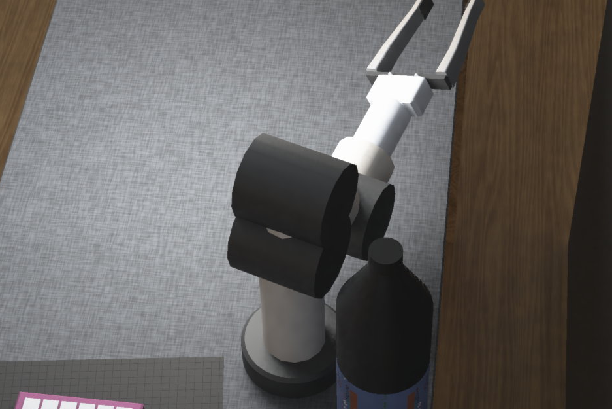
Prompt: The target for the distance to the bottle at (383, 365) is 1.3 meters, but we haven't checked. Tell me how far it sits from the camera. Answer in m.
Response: 1.45 meters

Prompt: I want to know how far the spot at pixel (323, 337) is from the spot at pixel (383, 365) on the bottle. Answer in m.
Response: 0.22 meters

